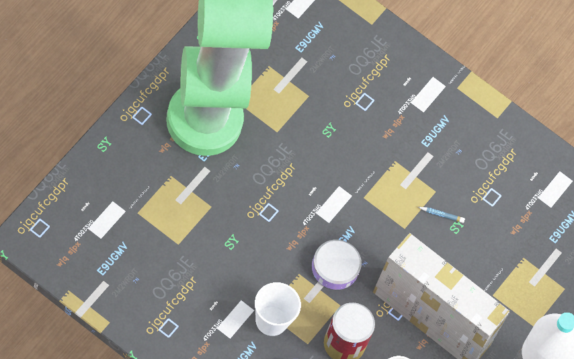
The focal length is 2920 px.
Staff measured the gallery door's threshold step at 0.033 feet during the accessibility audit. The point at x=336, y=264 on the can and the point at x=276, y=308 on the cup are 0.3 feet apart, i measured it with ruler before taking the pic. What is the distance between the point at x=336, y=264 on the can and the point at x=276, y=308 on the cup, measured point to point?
0.3 feet
